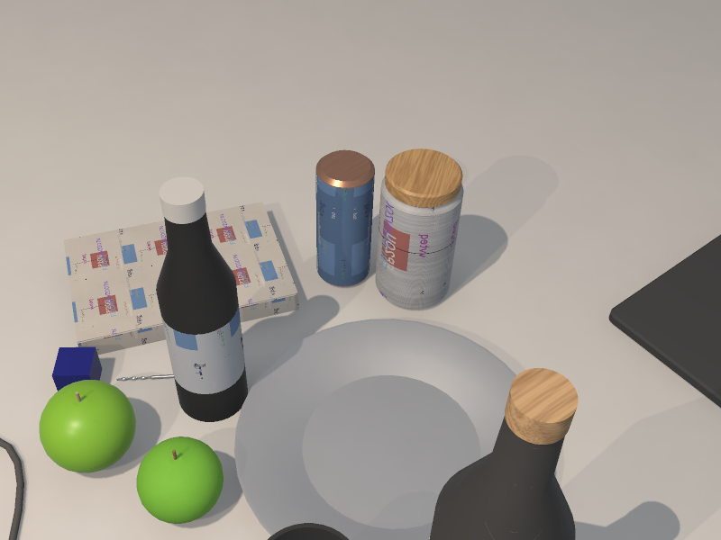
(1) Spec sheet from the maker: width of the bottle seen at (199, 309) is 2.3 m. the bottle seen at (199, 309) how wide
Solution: About 2.3 inches, going by the photo. Is 2.3 m a typo?
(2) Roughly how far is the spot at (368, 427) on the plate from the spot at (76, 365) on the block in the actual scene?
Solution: 10 inches
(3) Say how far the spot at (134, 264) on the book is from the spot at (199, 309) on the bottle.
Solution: 8.8 inches
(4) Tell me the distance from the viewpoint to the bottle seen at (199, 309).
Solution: 24.2 inches
